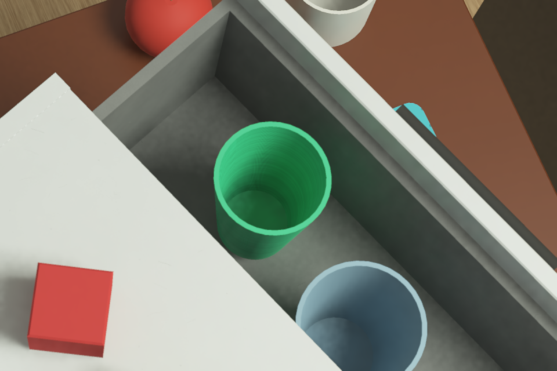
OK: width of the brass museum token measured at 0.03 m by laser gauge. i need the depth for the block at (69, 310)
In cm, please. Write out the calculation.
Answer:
True size: about 4.1 cm
Endpoints: (31, 305), (108, 314)
Size in pixels = sqrt((108 - 31)^2 + (314 - 305)^2) = 78 px
Focal length: about 1570 px
Depth = focal length * true size / size in pixels = 1570 * 4.1 / 78 = 82.5 cm
